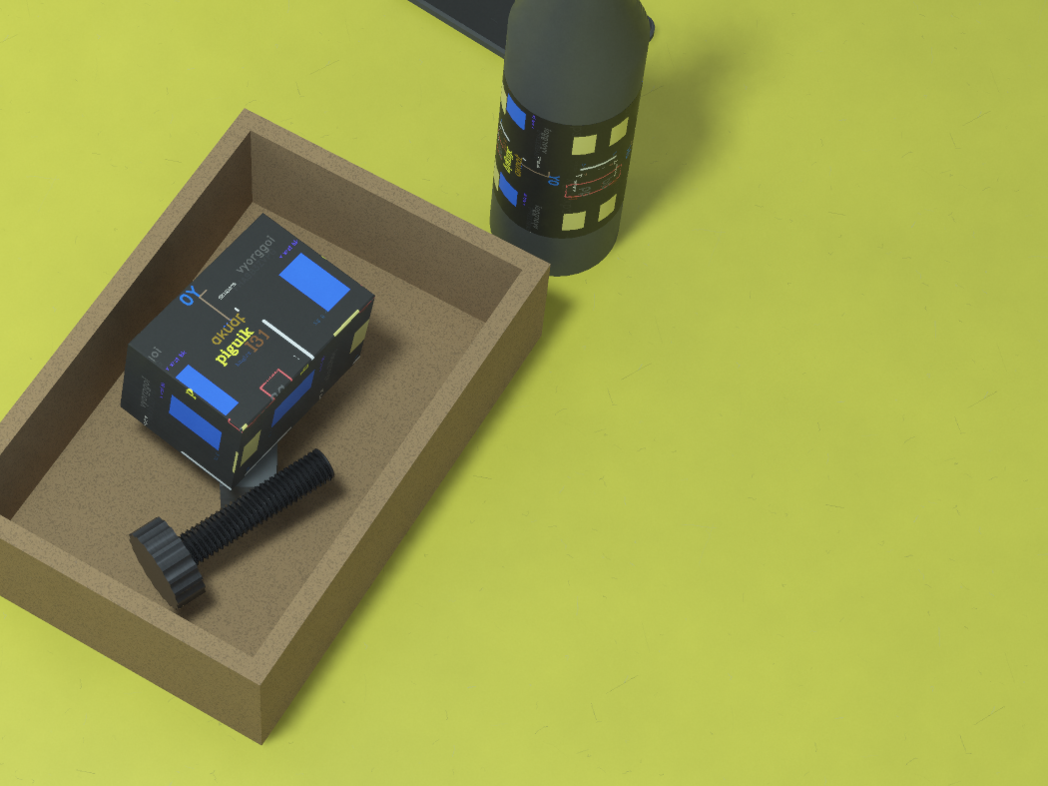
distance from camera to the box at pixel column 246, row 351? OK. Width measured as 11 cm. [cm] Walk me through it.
True size = 11.0 cm (your figure)
Opposite edges: (160, 436), (330, 261)
Size in the image = sqrt((330 - 160)^2 + (436 - 261)^2) = 244 px
Focal length: about 3030 px
Depth = focal length * true size / size in the image = 3030 * 11.0 / 244 = 136.6 cm
